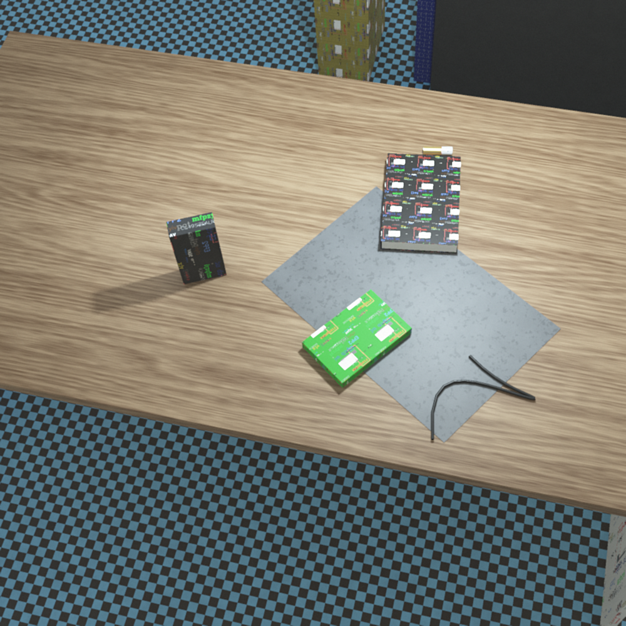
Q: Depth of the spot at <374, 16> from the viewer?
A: ~333cm.
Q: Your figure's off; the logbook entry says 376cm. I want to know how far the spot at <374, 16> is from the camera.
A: 376cm.
